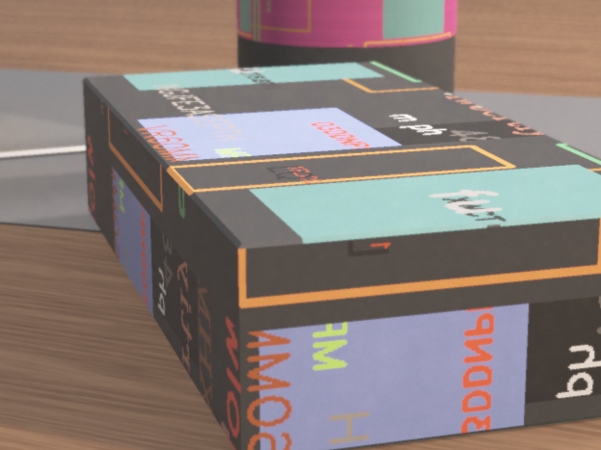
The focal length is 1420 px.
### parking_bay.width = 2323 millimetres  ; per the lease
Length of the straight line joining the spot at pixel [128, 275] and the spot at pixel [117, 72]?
324 millimetres

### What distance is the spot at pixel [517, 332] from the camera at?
258 millimetres

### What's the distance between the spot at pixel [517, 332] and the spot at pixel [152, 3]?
708 millimetres

